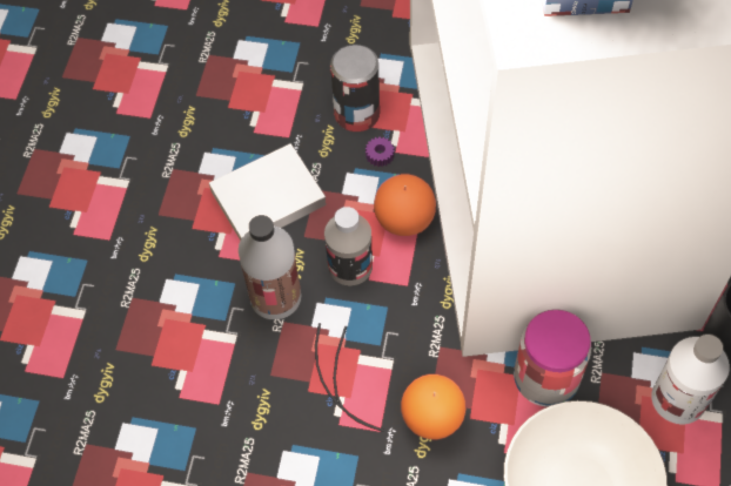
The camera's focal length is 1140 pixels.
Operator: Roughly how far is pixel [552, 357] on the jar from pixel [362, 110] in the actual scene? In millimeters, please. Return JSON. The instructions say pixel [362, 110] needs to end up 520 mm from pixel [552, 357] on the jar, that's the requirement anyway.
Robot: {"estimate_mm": 470}
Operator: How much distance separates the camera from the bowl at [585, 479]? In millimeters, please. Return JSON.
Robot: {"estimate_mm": 1384}
